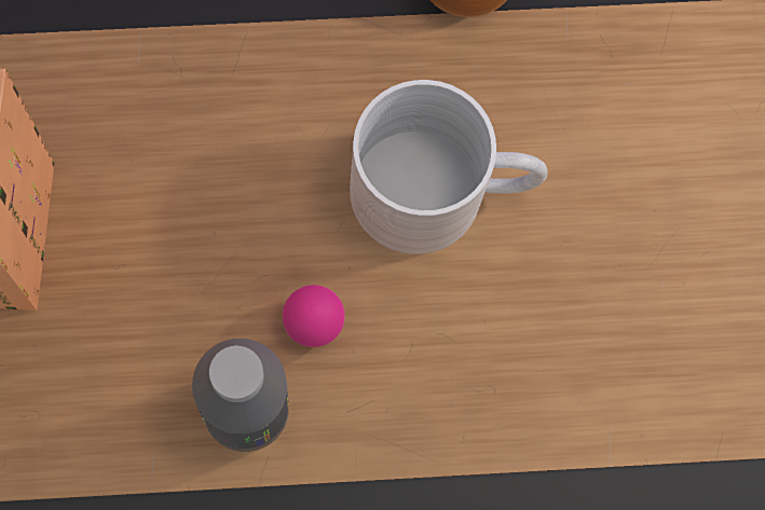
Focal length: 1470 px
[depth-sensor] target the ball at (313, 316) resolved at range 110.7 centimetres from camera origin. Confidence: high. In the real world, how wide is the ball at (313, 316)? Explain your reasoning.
Distance from the camera = 110.7 cm (from the question)
Edge pixels: (283, 315), (344, 315)
Apparent size = 344 - 283 = 61 px
Physical size = distance from the camera * apparent size / focal length = 110.7 * 61 / 1470 = 4.6 cm
